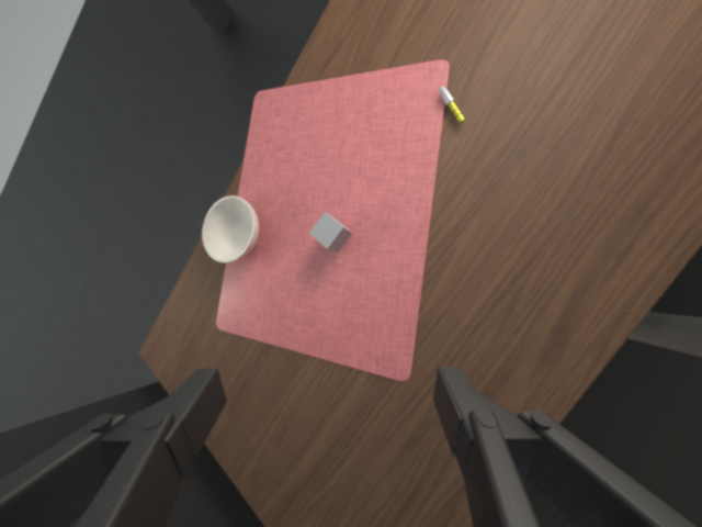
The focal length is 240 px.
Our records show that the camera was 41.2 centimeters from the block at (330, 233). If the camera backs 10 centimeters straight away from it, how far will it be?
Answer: It works out to 51.2 centimeters.
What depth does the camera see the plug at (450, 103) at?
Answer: 40.1 centimeters.
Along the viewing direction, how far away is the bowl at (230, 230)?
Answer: 54.5 centimeters from the camera.
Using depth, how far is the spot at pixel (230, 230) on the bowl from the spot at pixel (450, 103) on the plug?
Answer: 49.6 centimeters
